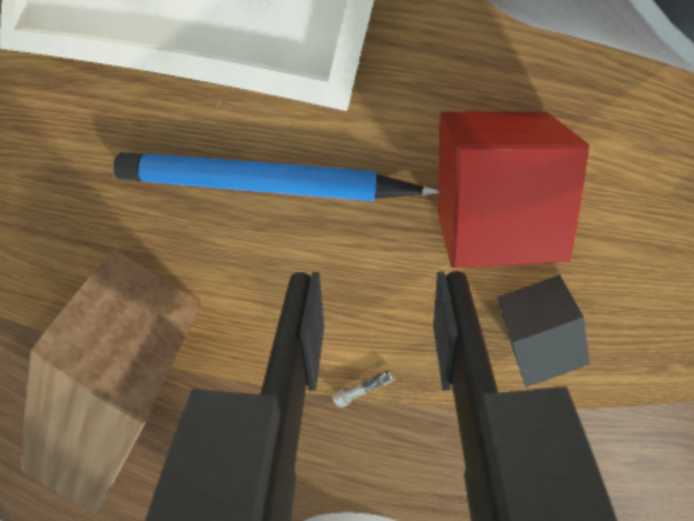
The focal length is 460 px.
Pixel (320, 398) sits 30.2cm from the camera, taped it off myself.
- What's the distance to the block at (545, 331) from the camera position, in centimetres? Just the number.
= 21.1
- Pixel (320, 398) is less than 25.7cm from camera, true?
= No
